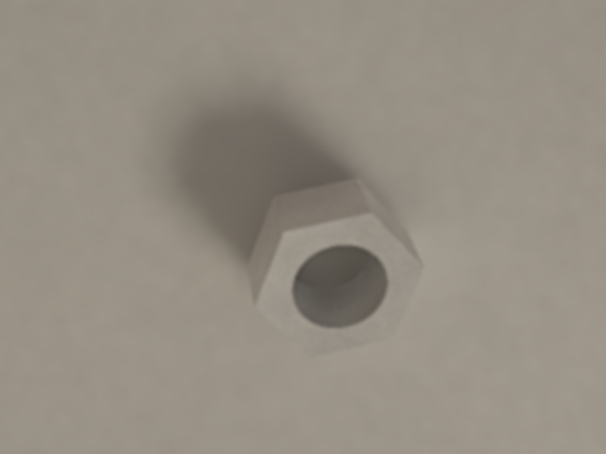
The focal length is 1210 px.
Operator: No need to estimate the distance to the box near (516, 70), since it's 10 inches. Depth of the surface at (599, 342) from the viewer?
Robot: The z-distance from the camera to the surface at (599, 342) is 11.4 inches.
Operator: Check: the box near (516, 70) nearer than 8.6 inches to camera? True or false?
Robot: False
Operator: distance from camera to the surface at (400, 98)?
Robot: The camera sees the surface at (400, 98) at a depth of 10 inches.
